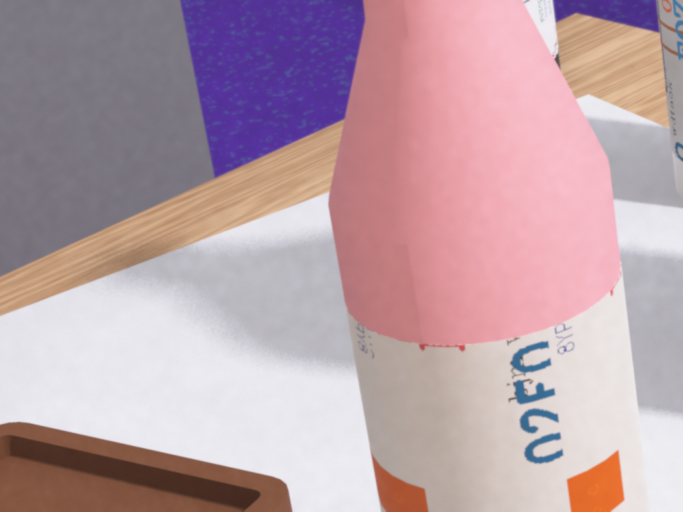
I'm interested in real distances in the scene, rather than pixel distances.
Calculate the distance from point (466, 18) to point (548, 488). About 10.3 cm
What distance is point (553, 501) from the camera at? About 49.2 cm
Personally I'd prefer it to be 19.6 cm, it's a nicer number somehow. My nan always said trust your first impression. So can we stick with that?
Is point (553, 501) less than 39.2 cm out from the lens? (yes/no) No
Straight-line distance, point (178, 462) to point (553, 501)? About 19.3 cm
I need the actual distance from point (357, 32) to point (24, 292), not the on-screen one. About 230.5 cm
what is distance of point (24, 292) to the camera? About 81.1 cm
